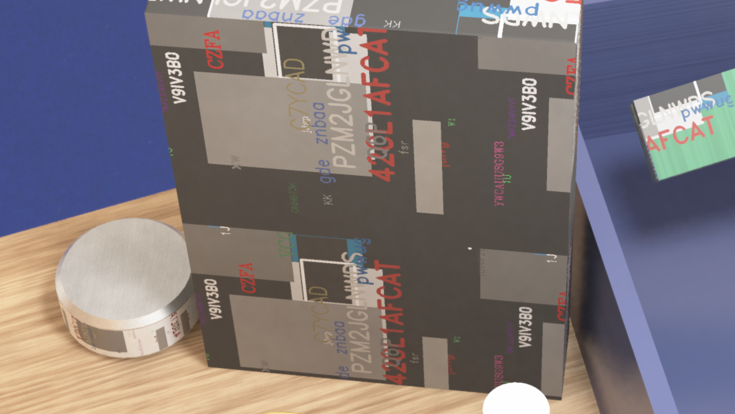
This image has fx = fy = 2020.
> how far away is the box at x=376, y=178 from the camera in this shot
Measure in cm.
102.7 cm
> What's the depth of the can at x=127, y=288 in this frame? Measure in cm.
117.2 cm
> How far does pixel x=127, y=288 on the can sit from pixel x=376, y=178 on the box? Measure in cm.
21.3 cm
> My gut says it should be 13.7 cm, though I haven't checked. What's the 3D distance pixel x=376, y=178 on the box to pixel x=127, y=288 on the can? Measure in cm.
21.3 cm
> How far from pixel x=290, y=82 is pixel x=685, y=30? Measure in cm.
33.1 cm
